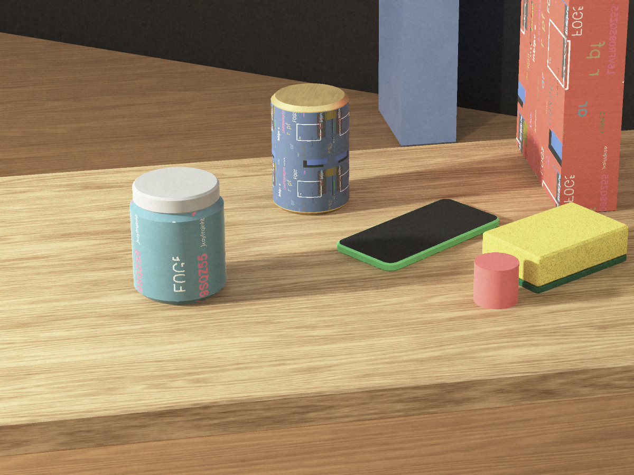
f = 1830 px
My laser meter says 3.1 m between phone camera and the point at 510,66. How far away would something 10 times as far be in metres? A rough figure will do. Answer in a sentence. That would be 31 m.
